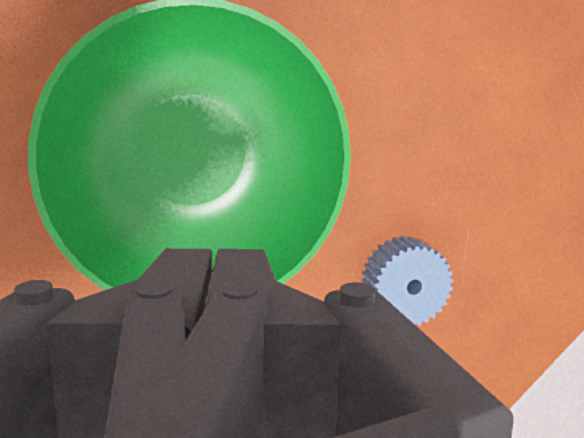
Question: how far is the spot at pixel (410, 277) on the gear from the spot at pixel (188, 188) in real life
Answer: 12.4cm

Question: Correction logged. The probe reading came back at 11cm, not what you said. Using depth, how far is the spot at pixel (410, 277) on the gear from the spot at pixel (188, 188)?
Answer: 11cm

